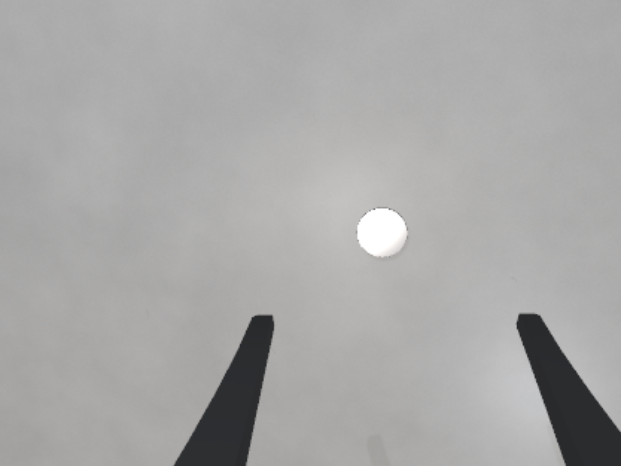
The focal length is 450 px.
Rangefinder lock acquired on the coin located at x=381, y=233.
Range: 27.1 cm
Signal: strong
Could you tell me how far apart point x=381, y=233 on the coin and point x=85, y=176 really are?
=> around 19.1 cm
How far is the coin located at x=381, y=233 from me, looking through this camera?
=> 27.1 cm
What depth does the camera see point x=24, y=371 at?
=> around 35.8 cm
